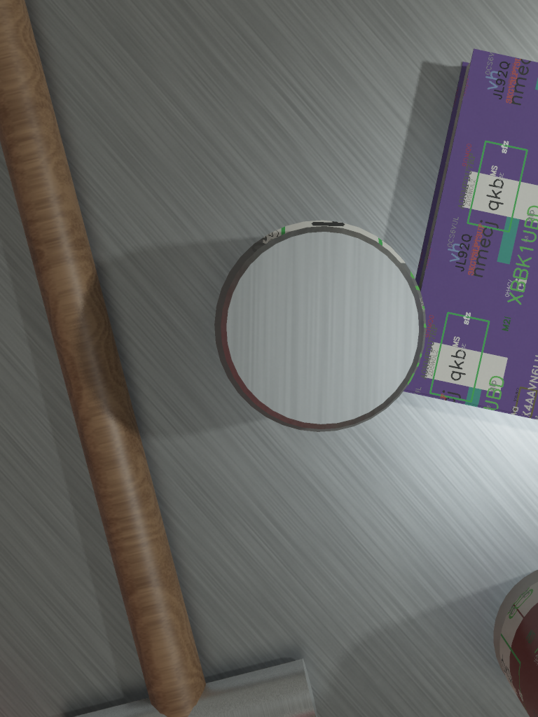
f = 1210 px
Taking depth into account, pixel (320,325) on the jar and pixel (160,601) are 15.7 cm apart.
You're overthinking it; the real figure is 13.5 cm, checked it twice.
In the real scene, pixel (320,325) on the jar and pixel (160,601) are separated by 13.5 cm, point to point.
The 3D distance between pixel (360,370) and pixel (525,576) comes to 14.3 cm.
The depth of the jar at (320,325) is 35.1 cm.
